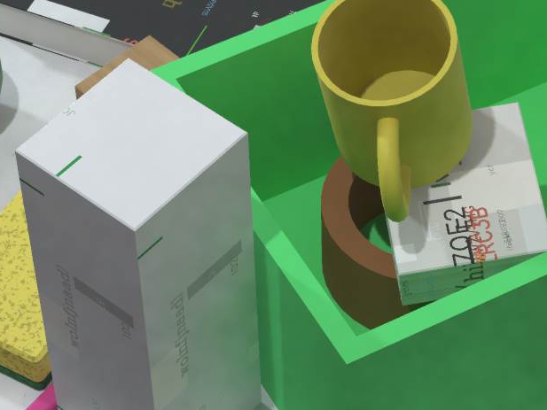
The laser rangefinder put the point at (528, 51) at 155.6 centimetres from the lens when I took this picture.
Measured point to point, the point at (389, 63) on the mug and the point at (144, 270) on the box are 27 centimetres apart.
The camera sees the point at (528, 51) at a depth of 155.6 centimetres.
